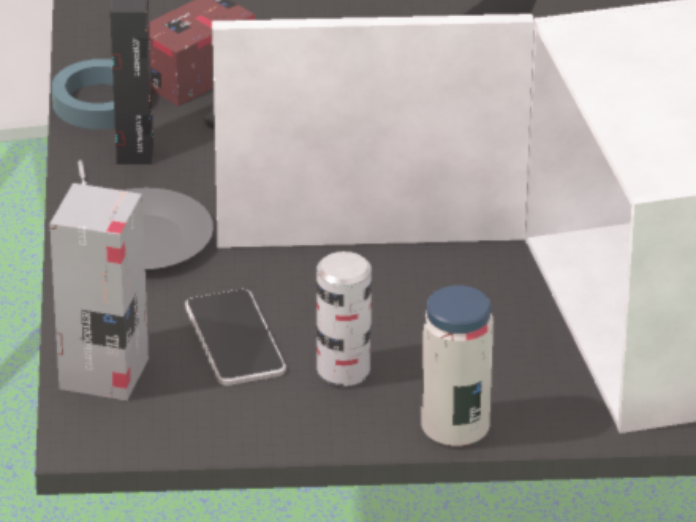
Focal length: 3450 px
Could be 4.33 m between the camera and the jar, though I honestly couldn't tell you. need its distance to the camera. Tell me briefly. Close to 3.3 m.
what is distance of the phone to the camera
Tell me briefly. Approximately 3.49 m.
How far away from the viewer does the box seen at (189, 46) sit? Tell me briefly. Somewhere near 3.81 m.
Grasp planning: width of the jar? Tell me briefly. Around 0.07 m, I'd say.
